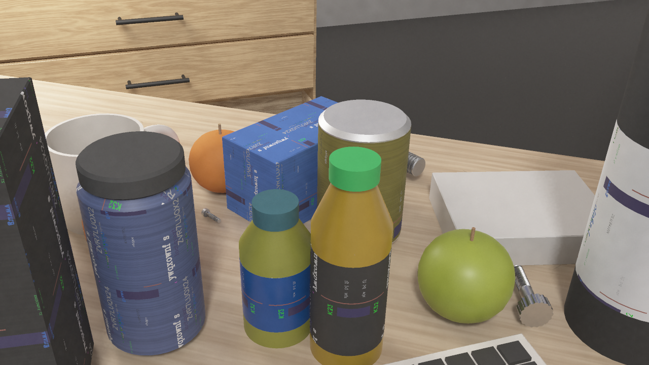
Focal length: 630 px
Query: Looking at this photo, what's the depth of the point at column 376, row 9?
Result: 3.207 m
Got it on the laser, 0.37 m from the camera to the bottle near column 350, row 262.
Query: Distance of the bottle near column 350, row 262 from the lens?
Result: 0.37 m
